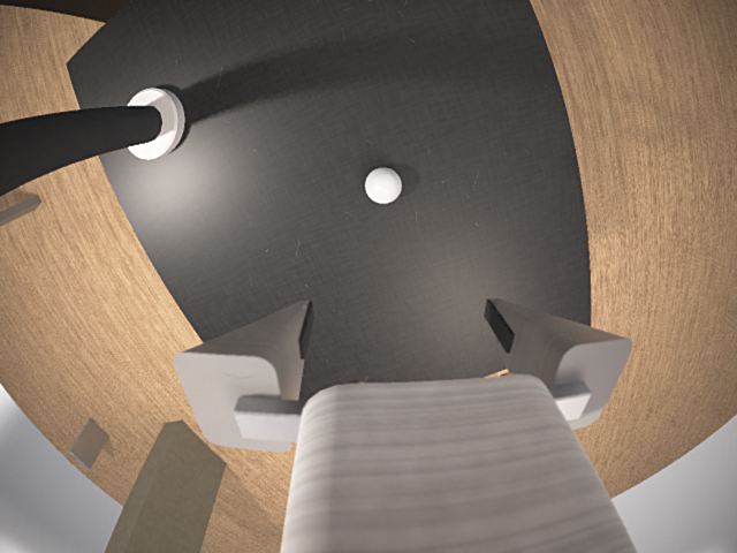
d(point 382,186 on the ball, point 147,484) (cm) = 206.8
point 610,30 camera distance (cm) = 87.1
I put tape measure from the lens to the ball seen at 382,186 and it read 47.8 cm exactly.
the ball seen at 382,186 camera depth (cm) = 47.8
